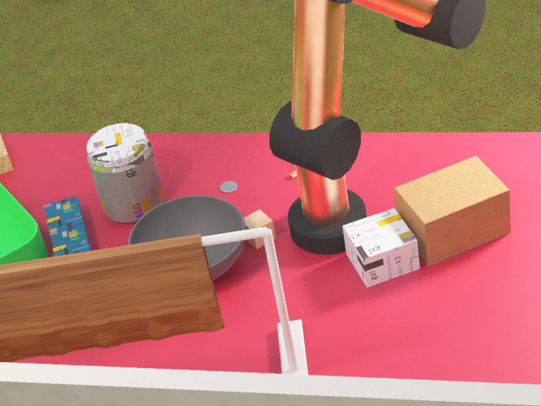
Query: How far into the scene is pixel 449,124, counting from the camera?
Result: 3.01 m
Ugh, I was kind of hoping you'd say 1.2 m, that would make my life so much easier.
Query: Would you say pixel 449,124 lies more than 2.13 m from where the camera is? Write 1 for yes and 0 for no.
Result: 1
